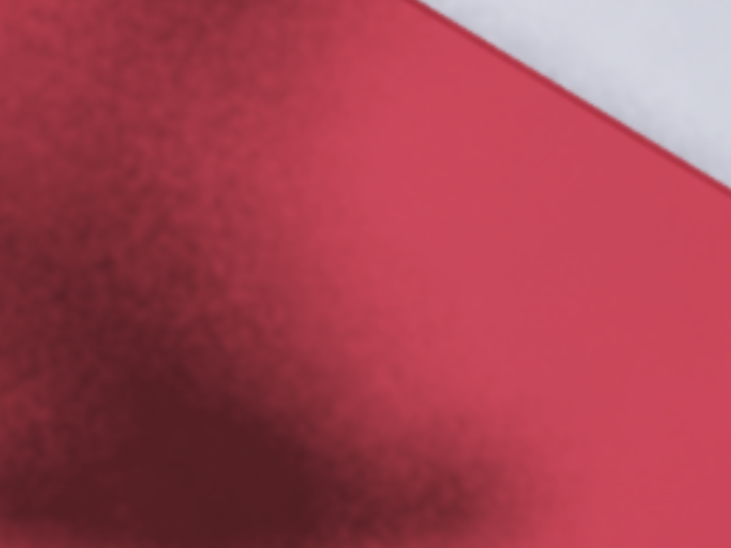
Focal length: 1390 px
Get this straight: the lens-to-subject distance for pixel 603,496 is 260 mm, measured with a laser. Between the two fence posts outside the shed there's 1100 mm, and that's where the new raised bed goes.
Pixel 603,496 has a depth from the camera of 260 mm.
